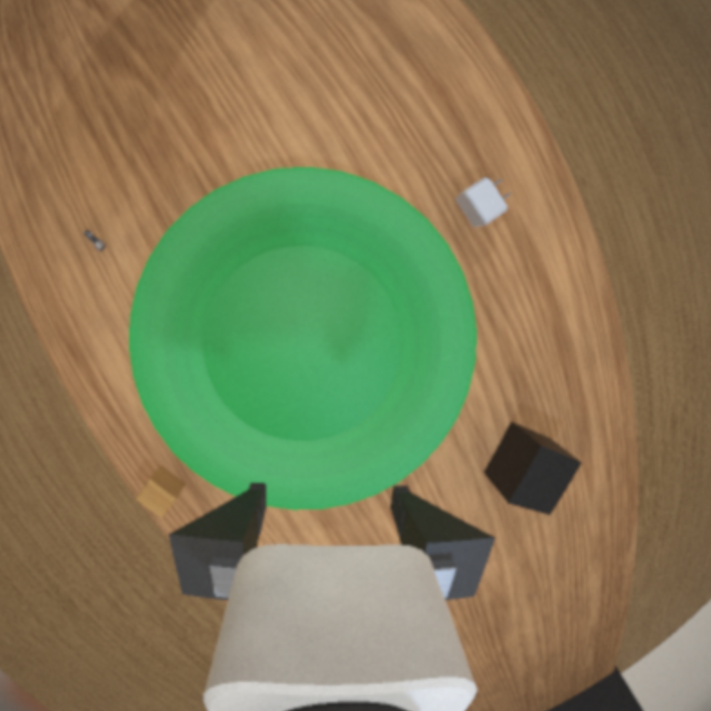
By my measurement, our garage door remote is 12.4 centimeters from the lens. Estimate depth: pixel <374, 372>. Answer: Roughly 29.2 centimeters.
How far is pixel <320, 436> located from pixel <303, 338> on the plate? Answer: They're about 8.1 centimeters apart.
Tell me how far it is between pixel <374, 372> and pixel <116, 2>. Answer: That's roughly 45 centimeters.
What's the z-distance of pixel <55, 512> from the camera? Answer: About 120.7 centimeters.
